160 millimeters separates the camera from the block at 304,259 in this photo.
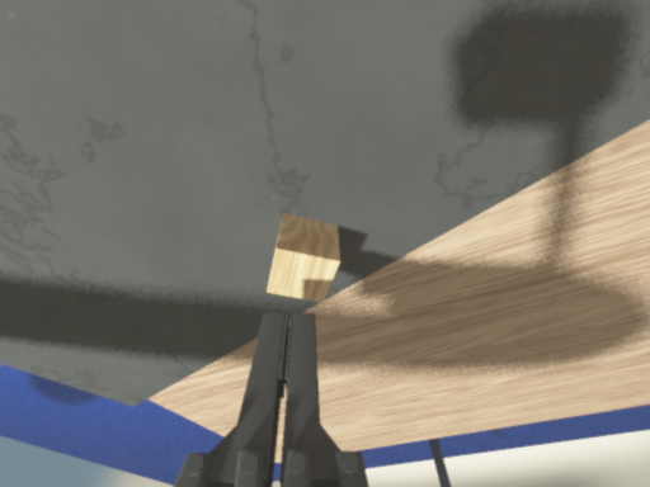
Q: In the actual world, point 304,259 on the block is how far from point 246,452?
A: 92 millimeters
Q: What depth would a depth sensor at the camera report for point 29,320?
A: 254 millimeters from the camera.
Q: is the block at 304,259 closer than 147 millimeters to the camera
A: nope
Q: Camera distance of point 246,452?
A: It's 92 millimeters away.
